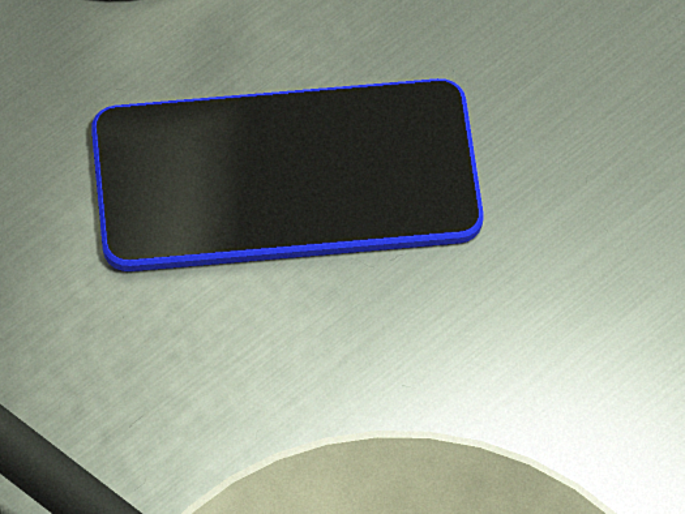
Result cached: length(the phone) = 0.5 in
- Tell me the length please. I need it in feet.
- Roughly 0.5 ft. The 0.5 in figure must have the wrong number or unit.
